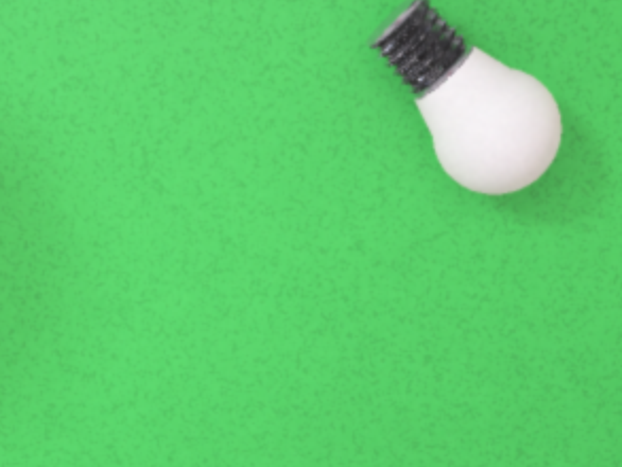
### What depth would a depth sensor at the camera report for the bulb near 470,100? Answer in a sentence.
I'd say 0.212 metres.

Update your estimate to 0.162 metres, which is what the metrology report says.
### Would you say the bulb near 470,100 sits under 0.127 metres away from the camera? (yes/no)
no

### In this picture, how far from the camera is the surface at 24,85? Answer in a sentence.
The camera is 0.178 metres from the surface at 24,85.

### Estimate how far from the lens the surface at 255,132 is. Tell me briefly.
Depth: 0.181 metres.

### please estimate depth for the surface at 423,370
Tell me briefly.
Depth: 0.196 metres.

